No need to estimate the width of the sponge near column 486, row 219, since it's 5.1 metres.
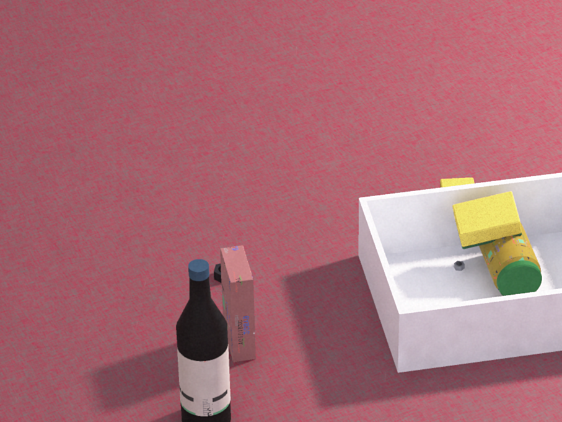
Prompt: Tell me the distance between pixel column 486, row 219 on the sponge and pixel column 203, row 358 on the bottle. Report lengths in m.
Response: 0.59 metres

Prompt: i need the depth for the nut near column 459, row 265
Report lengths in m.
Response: 3.63 metres

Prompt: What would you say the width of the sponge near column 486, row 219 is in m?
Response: I think there's been a mix-up: it looks like 0.1 metres, not 5.1 metres.

